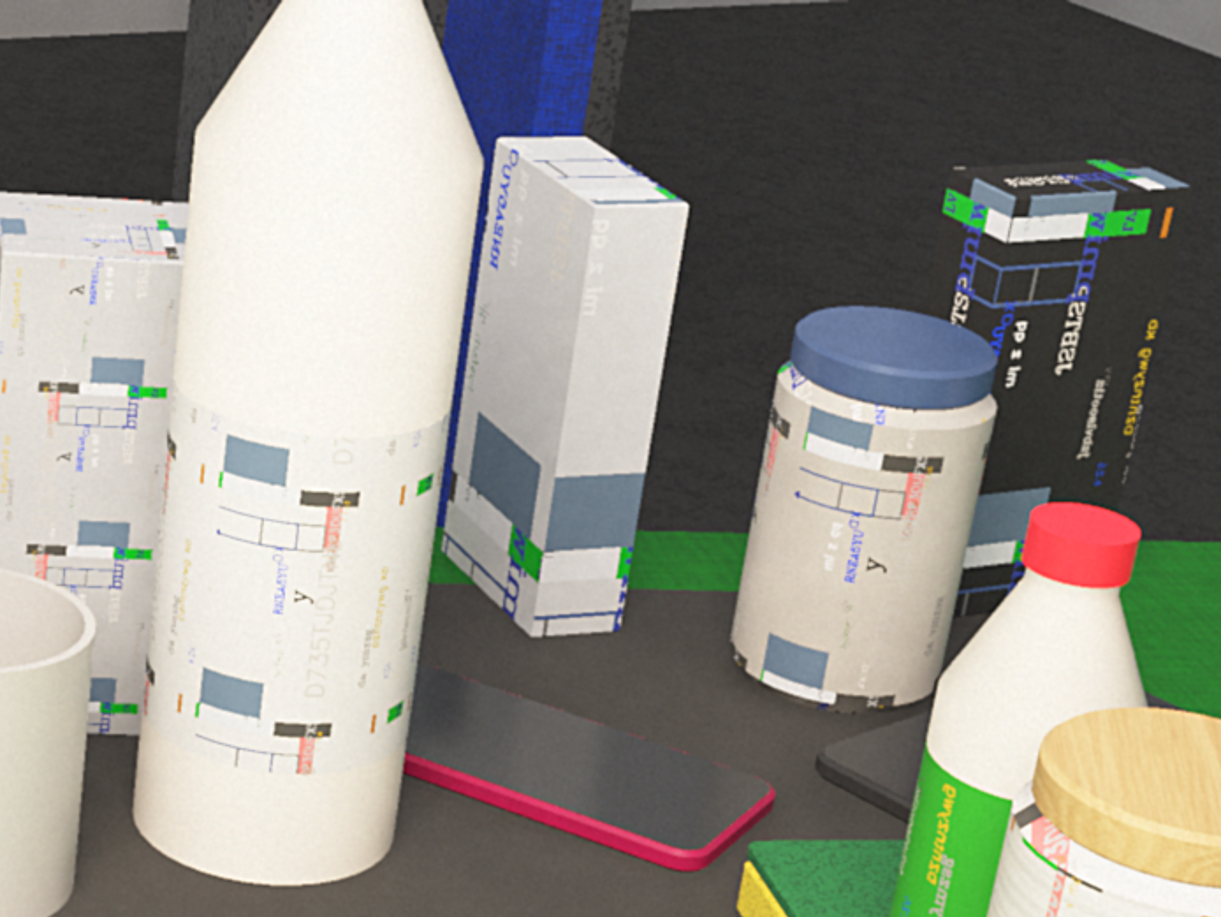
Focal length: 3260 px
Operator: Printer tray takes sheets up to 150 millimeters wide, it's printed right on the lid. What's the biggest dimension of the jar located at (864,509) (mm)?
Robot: 149
